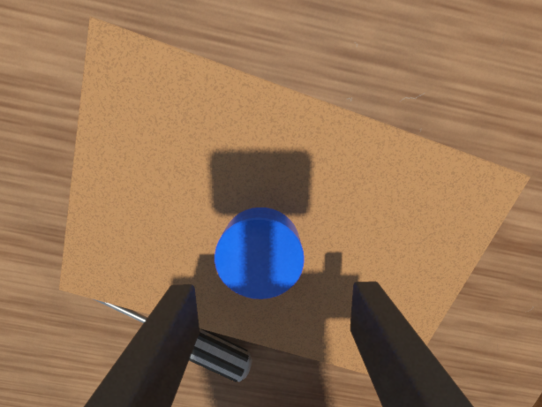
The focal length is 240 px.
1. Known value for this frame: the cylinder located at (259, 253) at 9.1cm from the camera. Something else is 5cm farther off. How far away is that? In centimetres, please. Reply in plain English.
That comes to 14.1cm.
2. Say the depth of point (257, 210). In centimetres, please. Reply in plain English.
The depth of point (257, 210) is 9.8cm.
